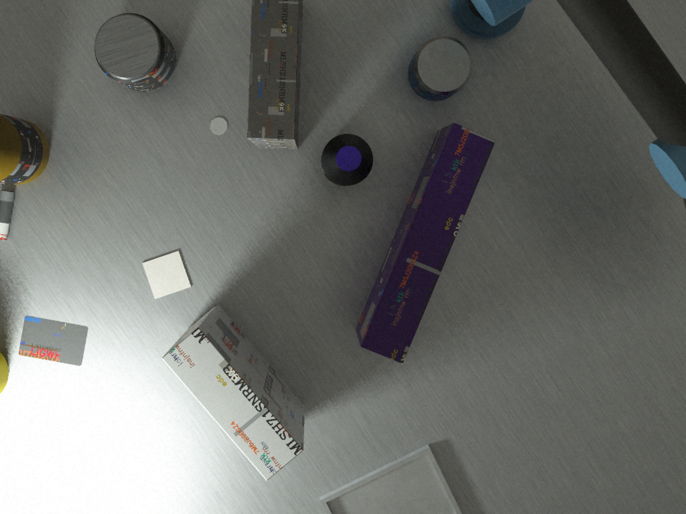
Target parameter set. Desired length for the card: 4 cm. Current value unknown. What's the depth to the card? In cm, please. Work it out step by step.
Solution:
True size ≈ 8.6 cm
Opposite edges: (21, 335), (84, 346)
Size in pixels = sqrt((84 - 21)^2 + (346 - 335)^2) = 64 px
Focal length ≈ 1210 px
Distance from the camera = focal length * true size / size in pixels = 1210 * 8.6 / 64 = 162.6 cm
